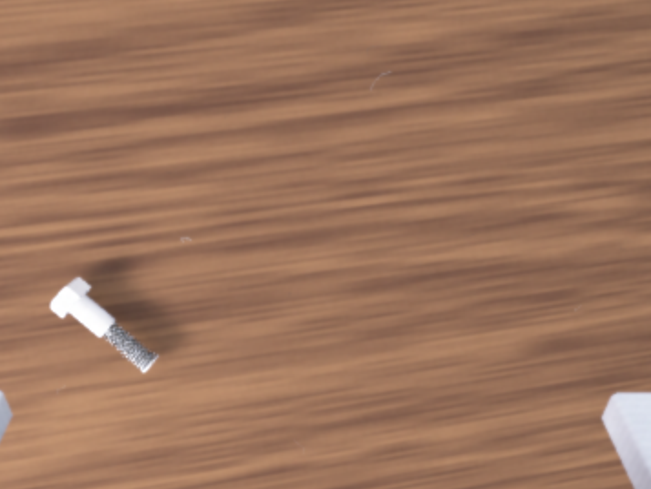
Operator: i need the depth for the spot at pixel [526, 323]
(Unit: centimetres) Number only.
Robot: 24.4
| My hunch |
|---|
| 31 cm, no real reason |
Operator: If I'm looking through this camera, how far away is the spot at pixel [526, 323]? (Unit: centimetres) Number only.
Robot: 24.4
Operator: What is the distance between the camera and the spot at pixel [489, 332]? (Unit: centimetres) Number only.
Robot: 24.2
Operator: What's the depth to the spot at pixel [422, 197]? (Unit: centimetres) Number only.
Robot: 23.4
